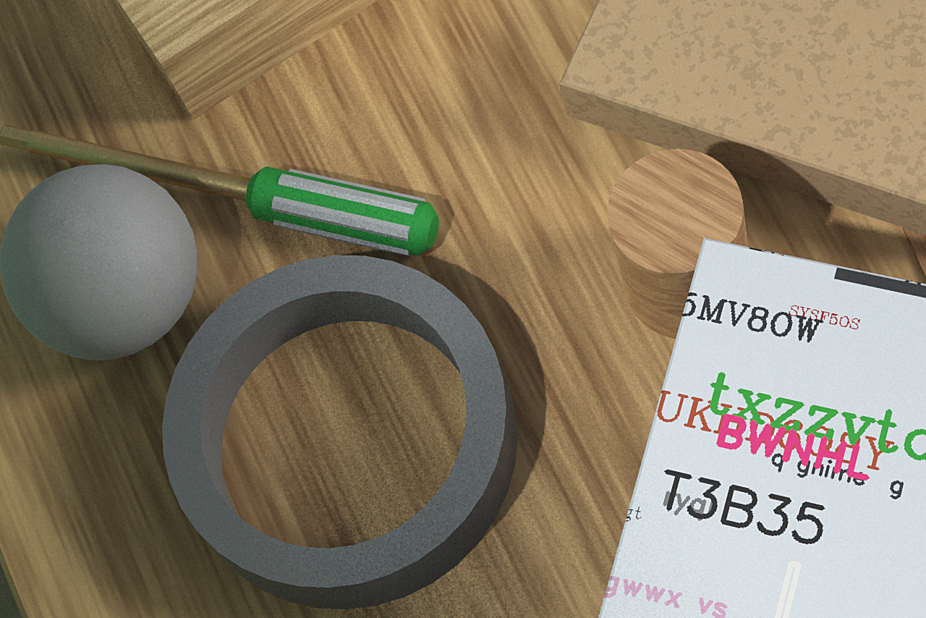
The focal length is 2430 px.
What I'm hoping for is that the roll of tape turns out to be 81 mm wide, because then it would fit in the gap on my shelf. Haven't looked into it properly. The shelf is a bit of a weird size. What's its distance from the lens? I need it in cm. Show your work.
Actual size: about 9.7 cm
Endpoints: (183, 511), (495, 355)
Apparent size = sqrt((495 - 183)^2 + (511 - 355)^2) = 349 px
Distance = focal length * actual size / apparent size = 2430 * 9.7 / 349 = 67.5 cm
